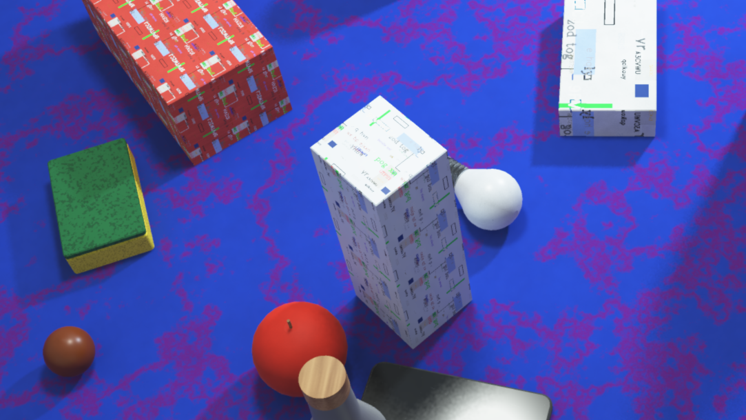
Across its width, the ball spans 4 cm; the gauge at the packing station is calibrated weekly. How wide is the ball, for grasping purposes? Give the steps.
Real span = 4.0 cm, as given
So the width is 4.0 cm.
